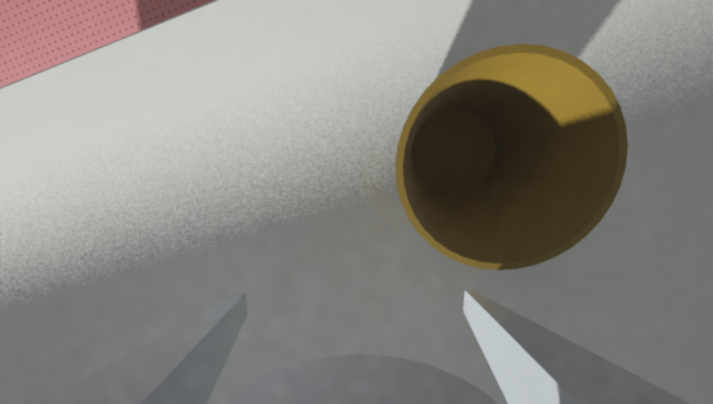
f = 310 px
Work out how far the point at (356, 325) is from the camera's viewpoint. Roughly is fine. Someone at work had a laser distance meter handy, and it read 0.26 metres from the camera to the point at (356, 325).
0.26 metres.
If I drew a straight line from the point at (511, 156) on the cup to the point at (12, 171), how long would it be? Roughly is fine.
0.38 metres.
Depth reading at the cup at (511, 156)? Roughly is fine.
0.2 metres.
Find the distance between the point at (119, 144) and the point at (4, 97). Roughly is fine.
0.09 metres.
